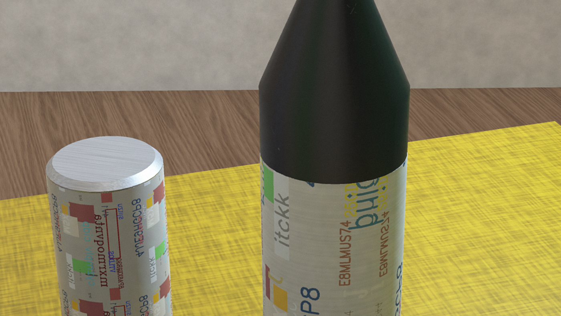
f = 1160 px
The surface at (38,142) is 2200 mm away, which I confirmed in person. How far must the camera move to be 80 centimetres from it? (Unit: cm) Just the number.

140

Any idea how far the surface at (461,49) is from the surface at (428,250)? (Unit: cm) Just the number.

178.8

